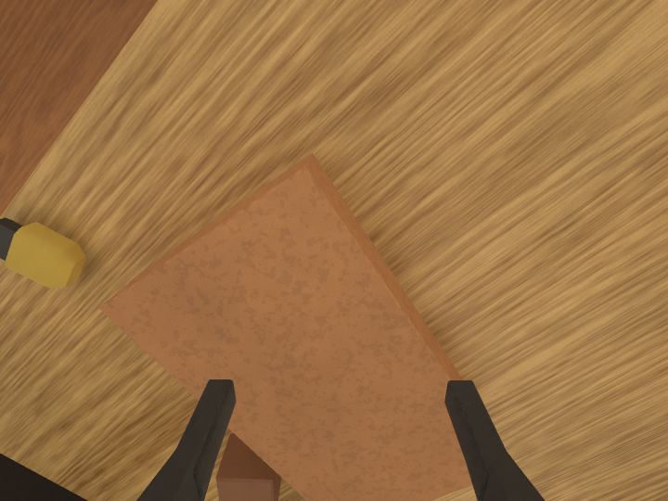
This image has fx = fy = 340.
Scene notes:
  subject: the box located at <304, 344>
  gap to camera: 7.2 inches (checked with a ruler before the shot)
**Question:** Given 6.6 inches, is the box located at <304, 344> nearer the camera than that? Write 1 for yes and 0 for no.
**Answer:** 0

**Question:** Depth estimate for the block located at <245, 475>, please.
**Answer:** 9.6 inches from the camera.

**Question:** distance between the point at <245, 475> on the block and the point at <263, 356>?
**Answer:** Straight line: 4.7 inches.

